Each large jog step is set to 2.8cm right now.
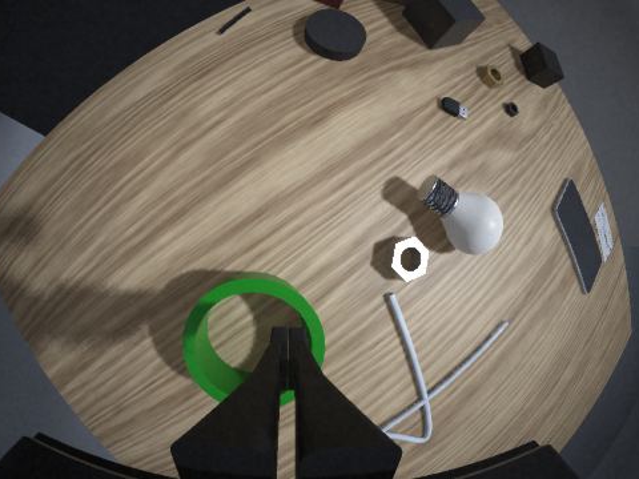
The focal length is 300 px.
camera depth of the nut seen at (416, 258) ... 24cm
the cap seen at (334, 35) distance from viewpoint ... 23cm
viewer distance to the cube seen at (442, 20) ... 22cm
